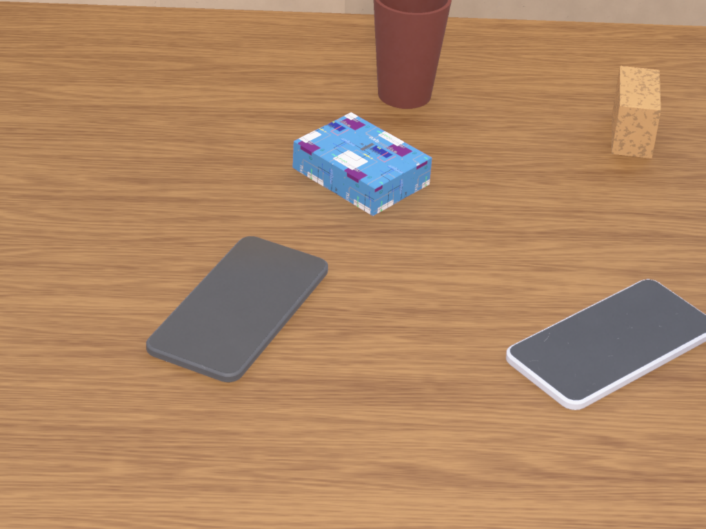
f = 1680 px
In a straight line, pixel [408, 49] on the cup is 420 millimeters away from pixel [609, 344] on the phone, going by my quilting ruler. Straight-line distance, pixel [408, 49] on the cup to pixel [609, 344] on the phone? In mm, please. 420 millimeters
